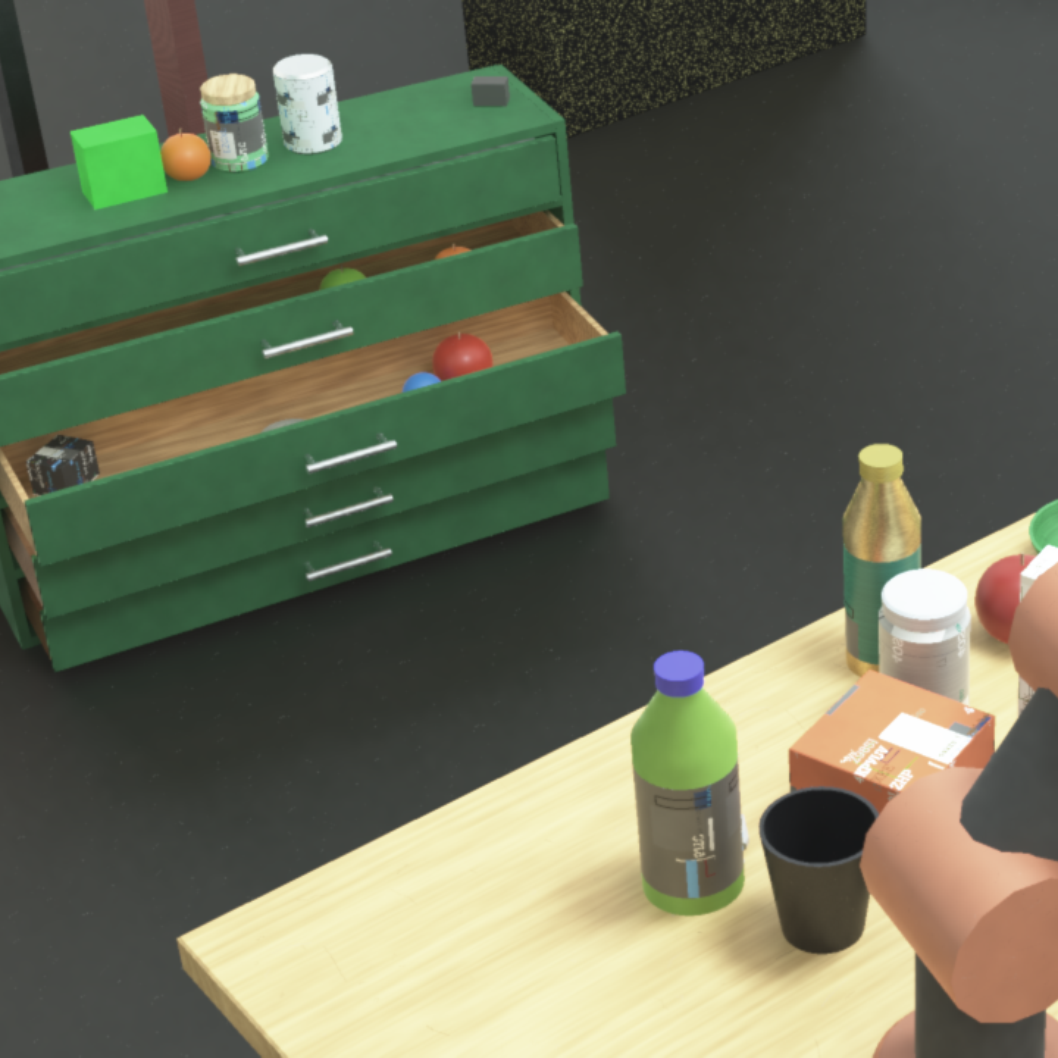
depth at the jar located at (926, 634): 1.7m
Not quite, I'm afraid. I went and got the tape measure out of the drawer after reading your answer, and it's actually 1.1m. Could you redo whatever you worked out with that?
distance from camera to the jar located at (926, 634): 1.1m
